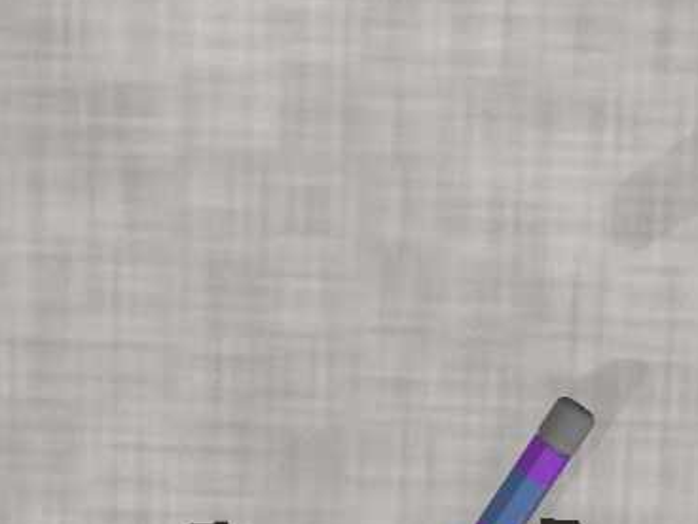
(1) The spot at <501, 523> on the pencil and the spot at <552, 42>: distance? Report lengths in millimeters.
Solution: 103 mm
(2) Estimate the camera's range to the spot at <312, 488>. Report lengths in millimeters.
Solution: 206 mm
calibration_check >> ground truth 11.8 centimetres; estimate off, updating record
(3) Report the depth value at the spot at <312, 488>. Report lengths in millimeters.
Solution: 118 mm
